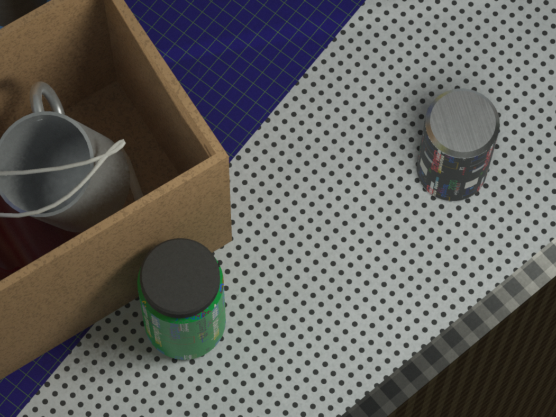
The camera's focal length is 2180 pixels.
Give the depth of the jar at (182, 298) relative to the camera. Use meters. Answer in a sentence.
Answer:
Along the camera's viewing axis, the jar at (182, 298) is 1.84 m out.
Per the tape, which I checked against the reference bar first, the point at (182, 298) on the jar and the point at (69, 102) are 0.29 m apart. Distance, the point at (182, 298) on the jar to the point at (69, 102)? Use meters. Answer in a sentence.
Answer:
The segment joining the point at (182, 298) on the jar and the point at (69, 102) has a length of 0.29 m.
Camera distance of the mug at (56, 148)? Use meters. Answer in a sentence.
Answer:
The depth at the mug at (56, 148) is 1.96 m.
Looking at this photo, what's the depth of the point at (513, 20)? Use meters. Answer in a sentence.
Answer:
The distance between the lens and the point at (513, 20) is 2.12 m.
